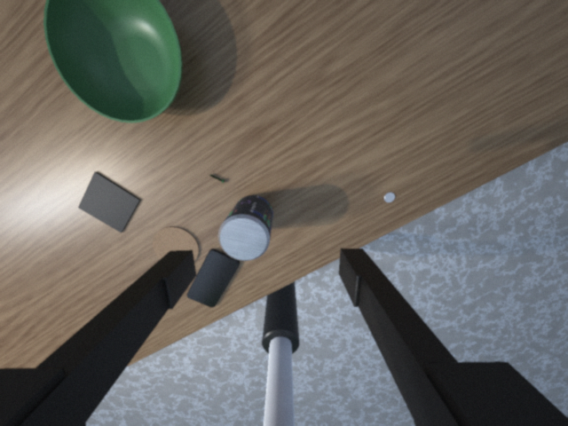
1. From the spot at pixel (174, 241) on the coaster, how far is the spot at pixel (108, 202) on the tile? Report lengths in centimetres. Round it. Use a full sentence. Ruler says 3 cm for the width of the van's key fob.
As the crow flies, the spot at pixel (174, 241) on the coaster to the spot at pixel (108, 202) on the tile is 13 cm.
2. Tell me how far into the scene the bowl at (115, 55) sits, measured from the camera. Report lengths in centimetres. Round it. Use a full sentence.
Along the camera's viewing axis, the bowl at (115, 55) is 30 cm out.
